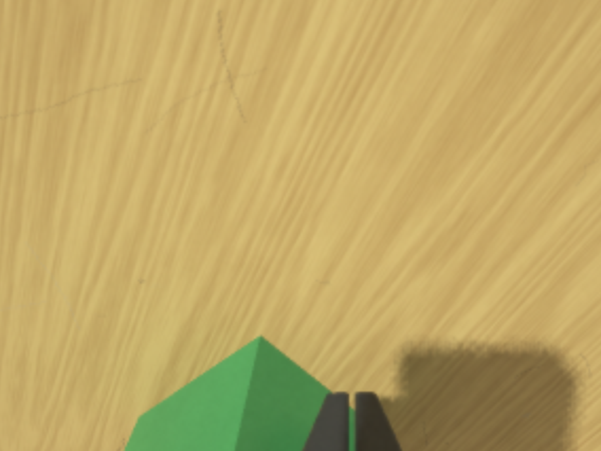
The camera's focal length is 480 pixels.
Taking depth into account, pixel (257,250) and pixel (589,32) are 8cm apart.
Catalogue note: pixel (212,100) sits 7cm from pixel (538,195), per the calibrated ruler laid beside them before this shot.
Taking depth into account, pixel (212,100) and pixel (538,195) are 7cm apart.
